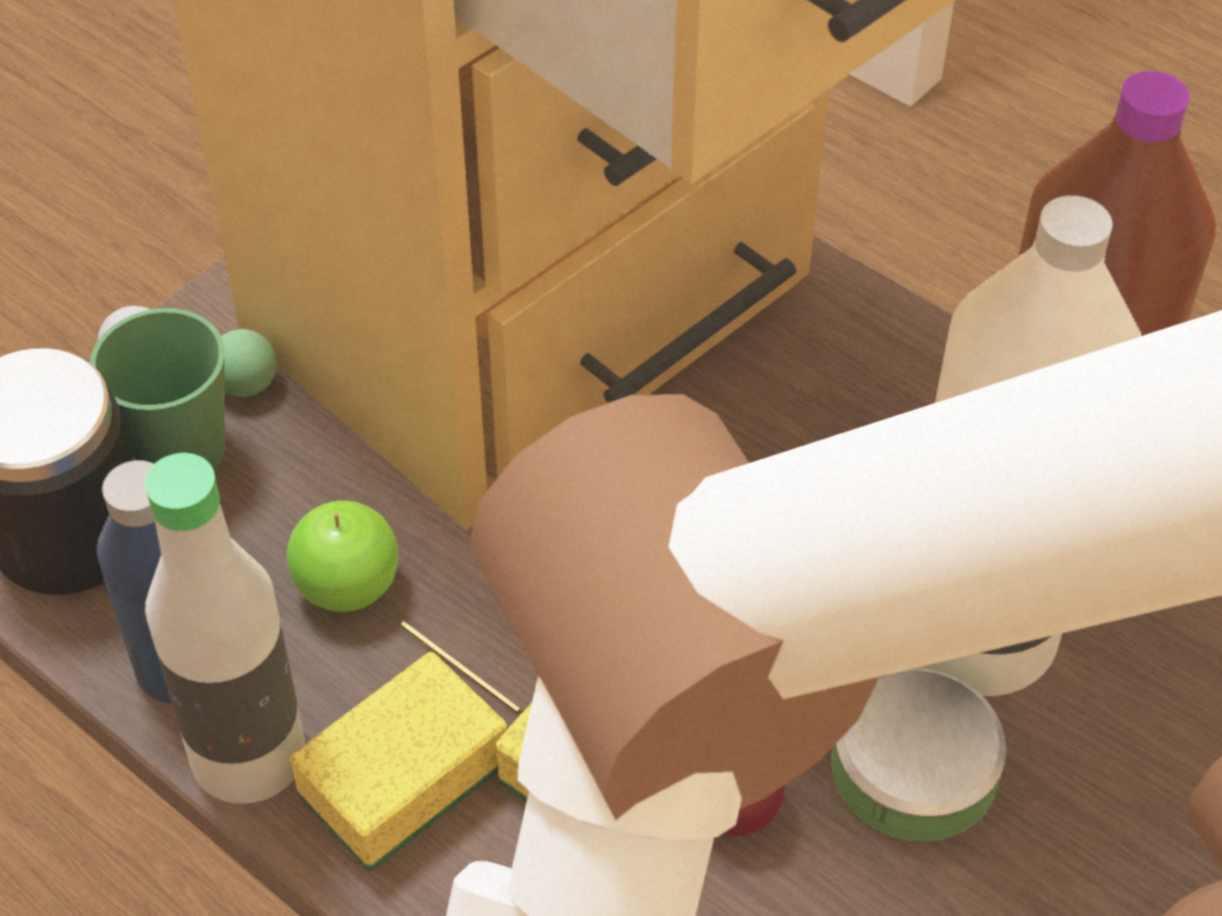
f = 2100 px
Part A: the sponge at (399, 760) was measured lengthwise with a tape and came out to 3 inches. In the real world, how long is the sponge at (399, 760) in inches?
3

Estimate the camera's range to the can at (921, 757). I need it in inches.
31.4

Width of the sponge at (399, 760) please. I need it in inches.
2.1

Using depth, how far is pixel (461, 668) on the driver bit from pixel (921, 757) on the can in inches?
7.4

